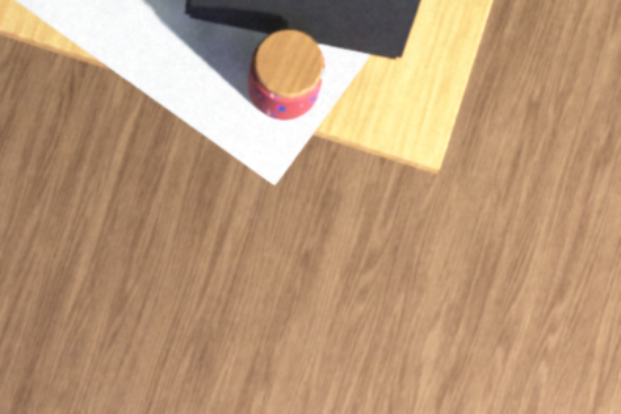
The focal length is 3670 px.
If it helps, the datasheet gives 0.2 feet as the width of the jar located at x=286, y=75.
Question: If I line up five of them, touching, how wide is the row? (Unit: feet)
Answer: 1

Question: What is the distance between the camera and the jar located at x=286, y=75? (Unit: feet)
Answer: 10.2

